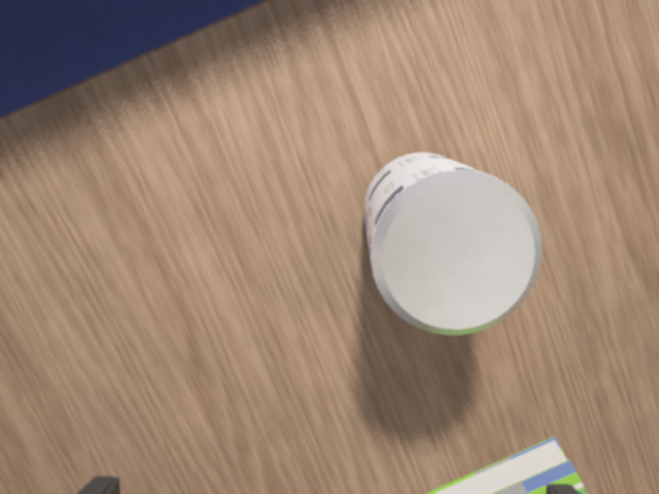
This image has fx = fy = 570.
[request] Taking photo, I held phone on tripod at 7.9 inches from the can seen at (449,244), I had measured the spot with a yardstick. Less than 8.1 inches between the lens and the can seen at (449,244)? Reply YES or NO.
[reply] YES
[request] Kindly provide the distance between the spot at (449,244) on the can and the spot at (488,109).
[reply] approximately 5.1 inches
